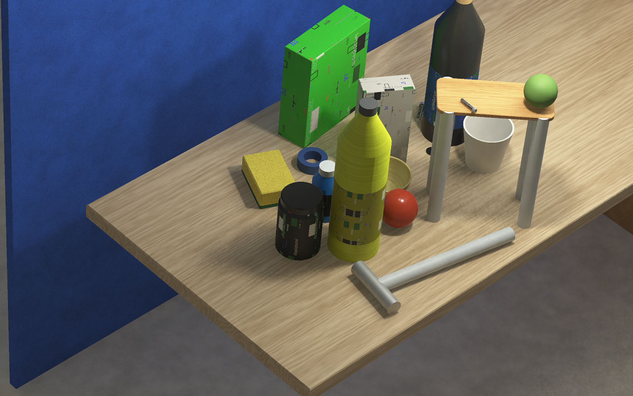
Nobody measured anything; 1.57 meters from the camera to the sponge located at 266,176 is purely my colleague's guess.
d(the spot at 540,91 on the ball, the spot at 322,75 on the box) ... 0.42 meters
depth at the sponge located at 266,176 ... 4.05 meters
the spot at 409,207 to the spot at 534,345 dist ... 0.82 meters
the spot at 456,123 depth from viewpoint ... 4.16 meters
